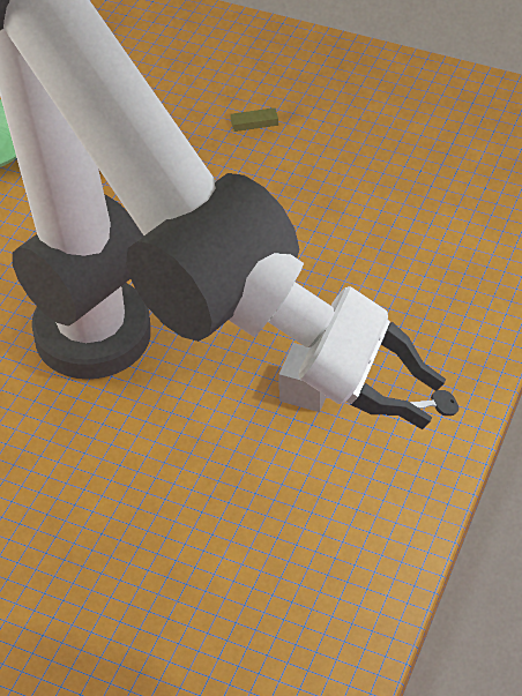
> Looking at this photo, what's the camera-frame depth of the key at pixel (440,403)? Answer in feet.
Maybe 4.6 feet.
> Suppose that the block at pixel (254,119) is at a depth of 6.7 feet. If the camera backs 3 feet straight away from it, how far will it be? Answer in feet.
That comes to 9.7 feet.
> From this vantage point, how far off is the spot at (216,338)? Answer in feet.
5.9 feet from the camera.
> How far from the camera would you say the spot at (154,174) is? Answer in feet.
The camera is 4.4 feet from the spot at (154,174).
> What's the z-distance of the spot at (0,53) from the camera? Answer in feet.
Depth: 4.8 feet.
